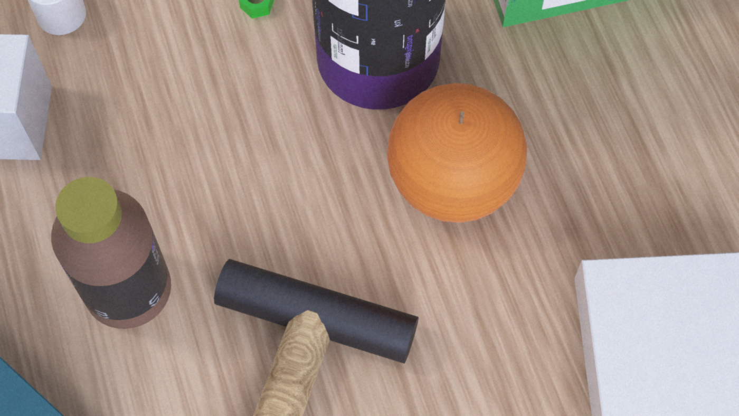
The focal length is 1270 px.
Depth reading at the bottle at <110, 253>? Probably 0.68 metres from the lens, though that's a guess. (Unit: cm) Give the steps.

Actual span ≈ 4.8 cm
Endpoints: (64, 271), (153, 233)
Span in pixels = √((153 - 64)² + (271 - 233)²) = 97 px
Distance = focal length × actual span / span in pixels = 1270 × 4.8 / 97 = 62.8 cm
